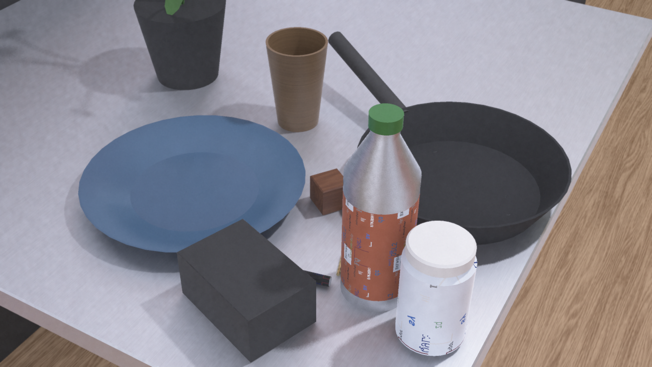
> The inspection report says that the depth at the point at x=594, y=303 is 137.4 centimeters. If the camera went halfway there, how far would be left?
68.7 centimeters
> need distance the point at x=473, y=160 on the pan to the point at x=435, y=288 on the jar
26.7 centimeters
